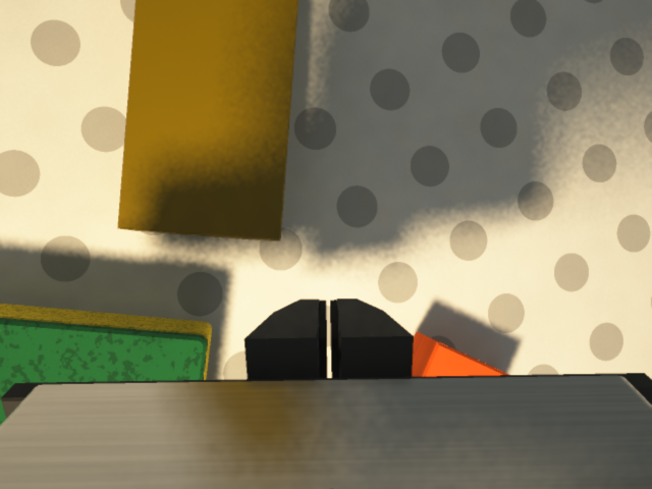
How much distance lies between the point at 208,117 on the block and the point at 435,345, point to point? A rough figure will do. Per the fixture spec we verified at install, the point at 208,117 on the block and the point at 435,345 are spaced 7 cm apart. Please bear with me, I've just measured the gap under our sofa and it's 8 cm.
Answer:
7 cm
